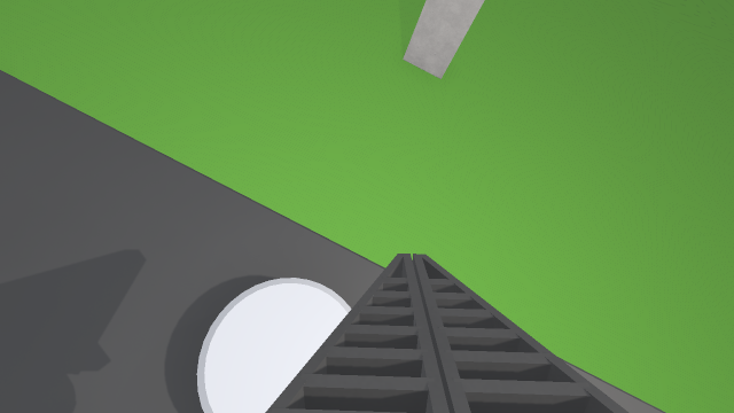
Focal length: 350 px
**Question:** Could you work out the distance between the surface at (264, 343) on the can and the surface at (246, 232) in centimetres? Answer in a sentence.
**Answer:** They're about 8.3 centimeters apart.

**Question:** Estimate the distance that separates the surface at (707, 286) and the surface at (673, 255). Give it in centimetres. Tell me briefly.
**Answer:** 16.9 centimeters or so.

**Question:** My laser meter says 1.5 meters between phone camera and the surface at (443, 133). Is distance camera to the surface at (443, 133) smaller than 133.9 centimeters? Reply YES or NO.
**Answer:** NO.

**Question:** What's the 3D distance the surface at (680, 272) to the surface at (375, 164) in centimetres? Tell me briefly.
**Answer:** 137.8 centimeters

